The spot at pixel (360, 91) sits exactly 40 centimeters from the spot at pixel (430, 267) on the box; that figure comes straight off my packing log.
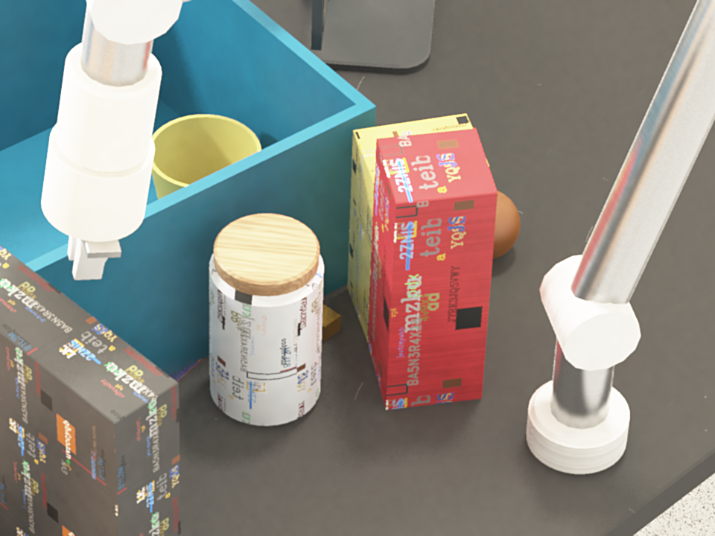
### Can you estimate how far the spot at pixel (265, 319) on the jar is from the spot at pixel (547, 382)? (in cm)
I get 25 centimeters.

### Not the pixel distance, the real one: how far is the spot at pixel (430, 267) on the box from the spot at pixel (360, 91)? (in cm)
It comes to 40 centimeters.

